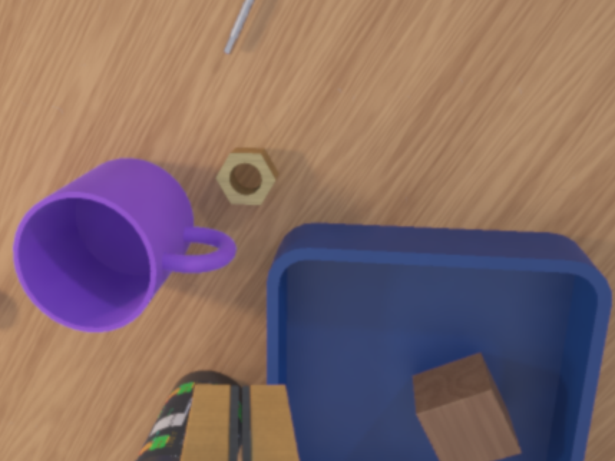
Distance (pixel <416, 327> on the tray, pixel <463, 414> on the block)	6 cm
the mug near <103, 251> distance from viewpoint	45 cm
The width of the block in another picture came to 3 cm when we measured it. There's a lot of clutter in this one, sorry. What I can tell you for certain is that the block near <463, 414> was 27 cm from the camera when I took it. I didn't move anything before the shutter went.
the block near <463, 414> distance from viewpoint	27 cm
